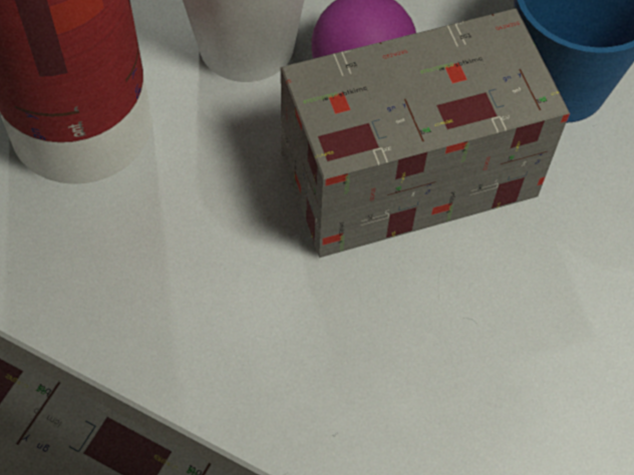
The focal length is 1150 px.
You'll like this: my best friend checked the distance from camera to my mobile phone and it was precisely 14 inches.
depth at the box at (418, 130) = 20.7 inches
